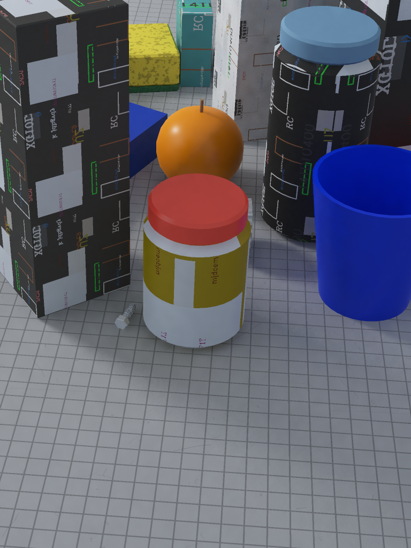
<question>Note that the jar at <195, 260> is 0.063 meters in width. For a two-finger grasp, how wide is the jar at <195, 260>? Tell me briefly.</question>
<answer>0.063 meters wide.</answer>
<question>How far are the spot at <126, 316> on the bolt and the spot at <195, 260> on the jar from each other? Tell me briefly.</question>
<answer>I get 0.084 meters.</answer>
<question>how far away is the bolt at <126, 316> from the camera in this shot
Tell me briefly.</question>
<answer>0.648 meters from the camera.</answer>
